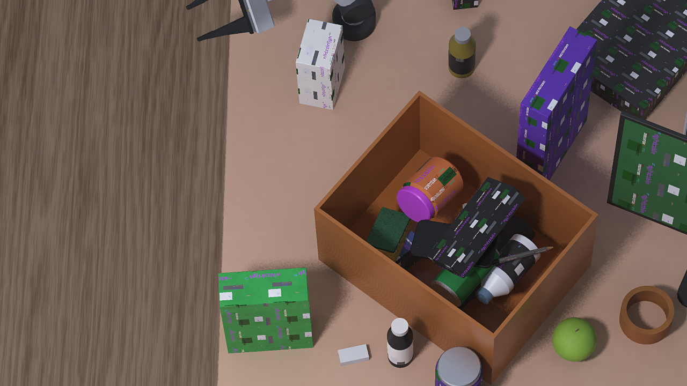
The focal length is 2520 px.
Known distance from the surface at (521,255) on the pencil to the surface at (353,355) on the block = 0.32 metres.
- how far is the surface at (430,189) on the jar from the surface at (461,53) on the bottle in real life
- It comes to 0.3 metres.
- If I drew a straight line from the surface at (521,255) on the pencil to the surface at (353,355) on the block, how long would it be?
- Straight line: 0.32 metres.
